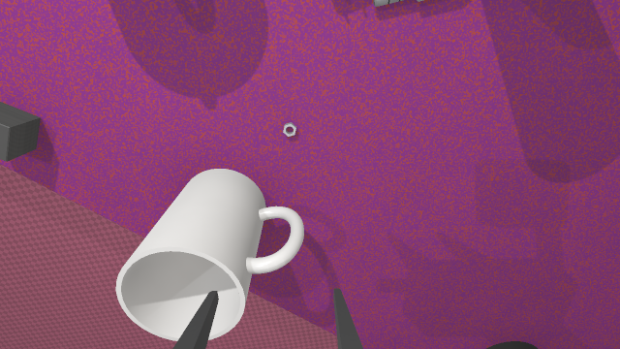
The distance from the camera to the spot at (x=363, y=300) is 0.34 m.
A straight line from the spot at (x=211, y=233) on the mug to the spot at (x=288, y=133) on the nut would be 0.1 m long.
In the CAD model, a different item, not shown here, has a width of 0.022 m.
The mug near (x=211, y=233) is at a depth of 0.19 m.
